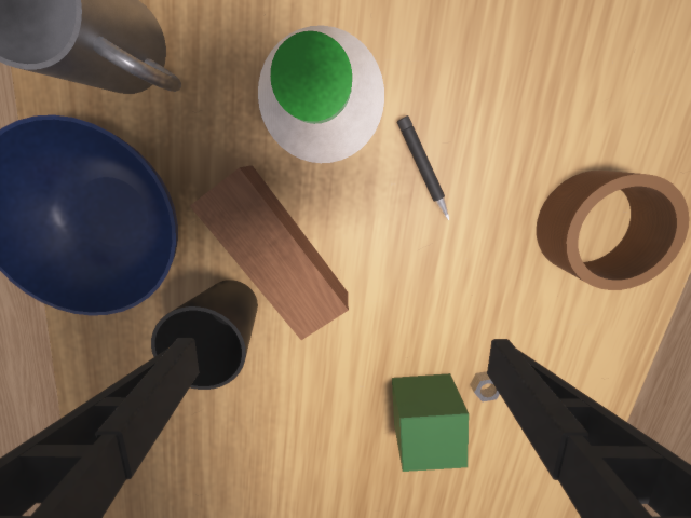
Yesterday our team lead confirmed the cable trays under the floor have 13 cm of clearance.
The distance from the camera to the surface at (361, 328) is 36 cm.
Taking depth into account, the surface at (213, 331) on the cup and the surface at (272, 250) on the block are 11 cm apart.
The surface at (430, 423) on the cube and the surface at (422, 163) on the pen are 23 cm apart.
